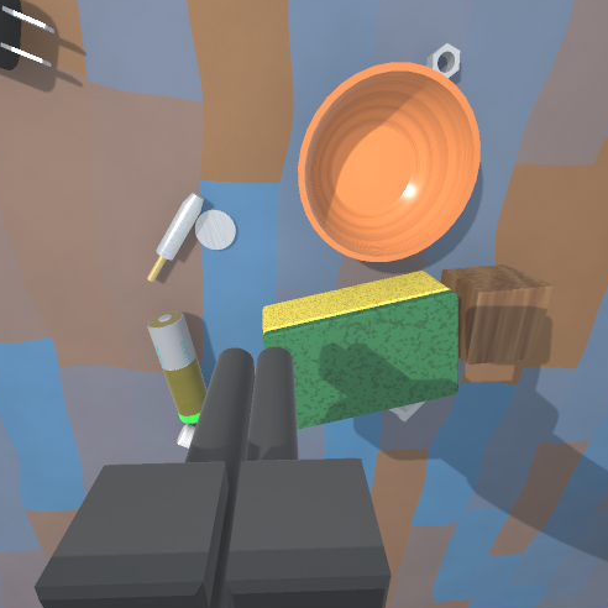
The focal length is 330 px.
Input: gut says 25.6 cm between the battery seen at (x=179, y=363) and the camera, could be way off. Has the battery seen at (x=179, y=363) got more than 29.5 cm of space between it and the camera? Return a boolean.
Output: False
